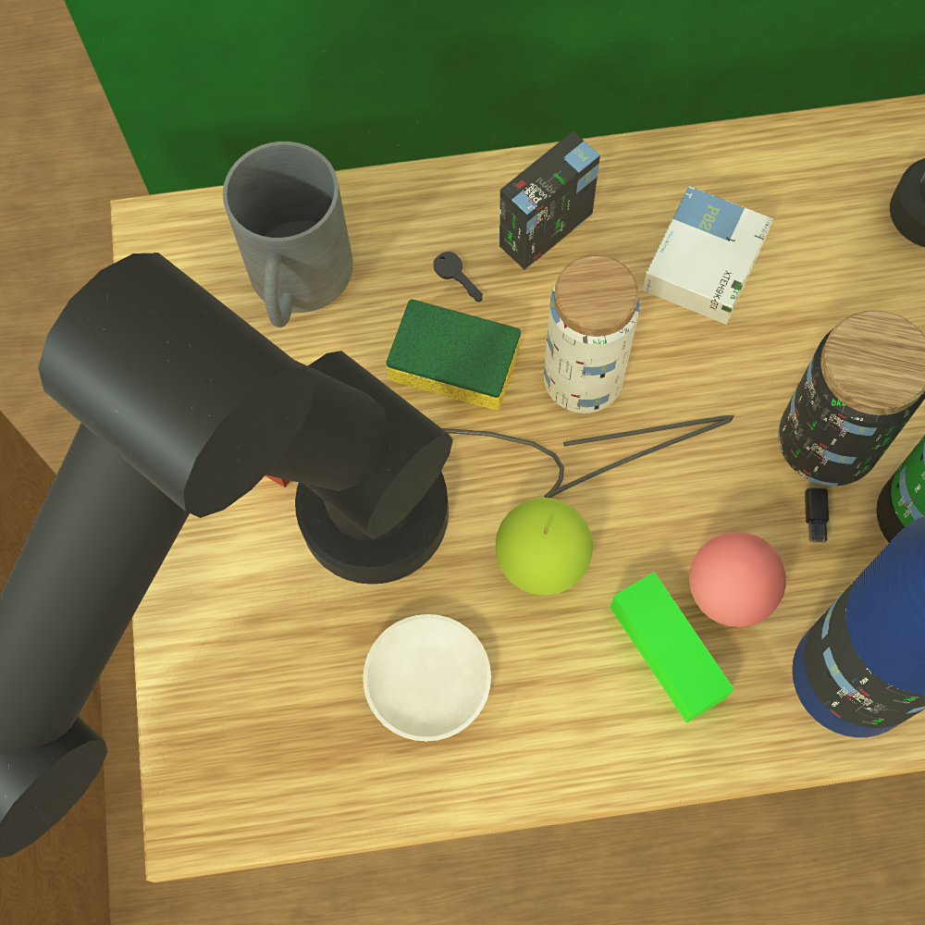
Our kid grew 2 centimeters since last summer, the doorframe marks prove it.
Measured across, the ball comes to 7 centimeters.
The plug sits 98 centimeters from the camera.
